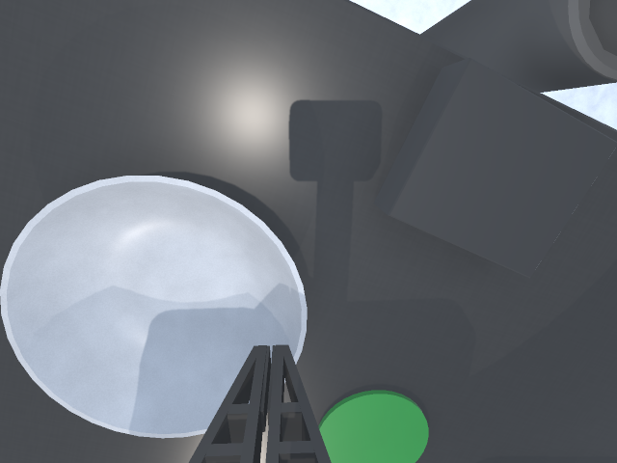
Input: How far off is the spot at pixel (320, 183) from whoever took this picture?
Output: I'd say 8.4 in.
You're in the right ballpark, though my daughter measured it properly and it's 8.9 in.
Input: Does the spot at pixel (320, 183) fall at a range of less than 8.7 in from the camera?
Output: Nope.
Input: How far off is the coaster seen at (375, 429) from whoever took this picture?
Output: Depth: 11.2 in.
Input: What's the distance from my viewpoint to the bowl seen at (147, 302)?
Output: 9.3 in.
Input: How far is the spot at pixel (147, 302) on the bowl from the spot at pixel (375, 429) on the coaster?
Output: I get 8.2 in.
